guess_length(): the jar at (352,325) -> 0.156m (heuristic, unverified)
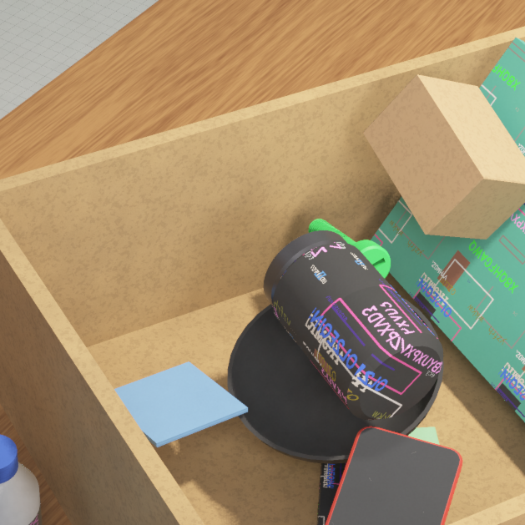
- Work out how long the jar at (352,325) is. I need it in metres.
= 0.136
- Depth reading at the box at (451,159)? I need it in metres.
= 1.119
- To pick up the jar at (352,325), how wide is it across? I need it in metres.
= 0.07
